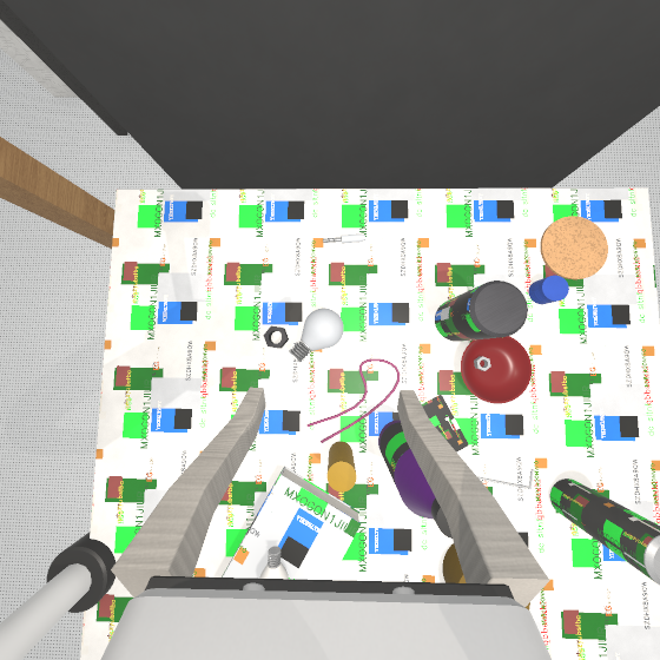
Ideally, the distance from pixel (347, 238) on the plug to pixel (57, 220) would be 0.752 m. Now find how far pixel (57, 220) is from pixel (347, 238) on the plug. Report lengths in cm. 127.4
